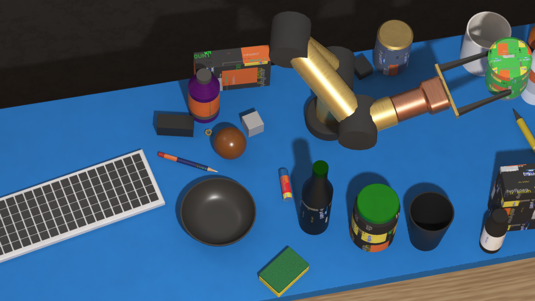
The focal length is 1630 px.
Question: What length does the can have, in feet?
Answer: Roughly 0.4 feet

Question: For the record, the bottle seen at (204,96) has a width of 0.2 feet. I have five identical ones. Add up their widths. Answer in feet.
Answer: 1 foot

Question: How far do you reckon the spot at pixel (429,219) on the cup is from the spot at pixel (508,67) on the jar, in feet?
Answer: Roughly 1.2 feet

